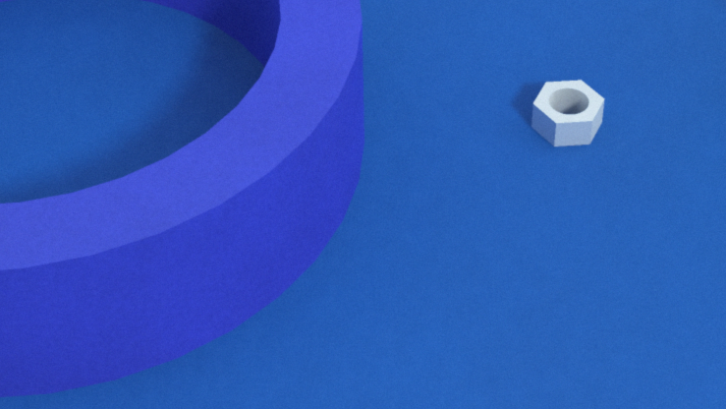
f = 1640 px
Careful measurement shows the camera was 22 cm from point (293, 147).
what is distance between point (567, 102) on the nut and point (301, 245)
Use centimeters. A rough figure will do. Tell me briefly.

Between point (567, 102) on the nut and point (301, 245), the distance is 5 cm.

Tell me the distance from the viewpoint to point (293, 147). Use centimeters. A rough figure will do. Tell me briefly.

The distance between the lens and point (293, 147) is 22 cm.

